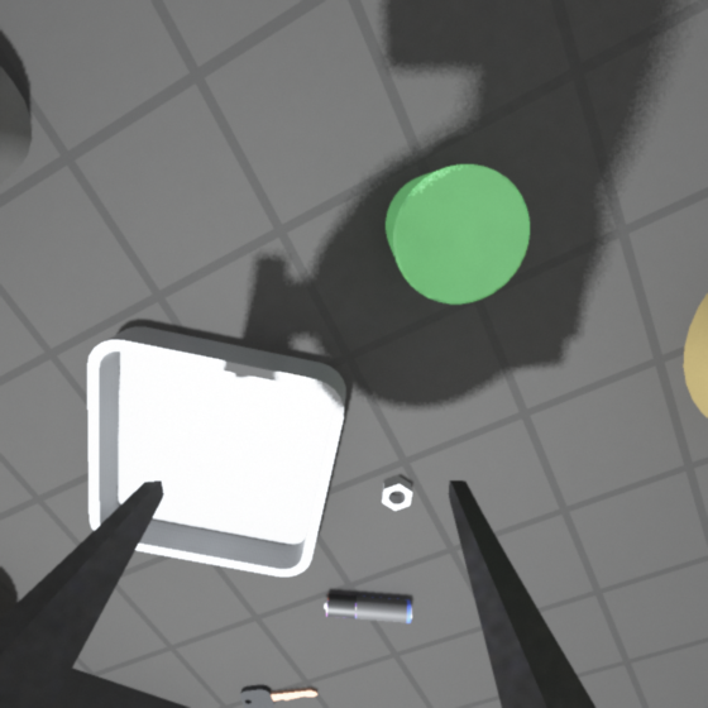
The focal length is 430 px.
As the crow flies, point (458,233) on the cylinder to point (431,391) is 9 centimetres.
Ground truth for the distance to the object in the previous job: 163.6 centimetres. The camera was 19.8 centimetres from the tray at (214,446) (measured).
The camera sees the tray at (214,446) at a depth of 19.8 centimetres.
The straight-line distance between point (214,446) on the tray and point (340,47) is 16.6 centimetres.
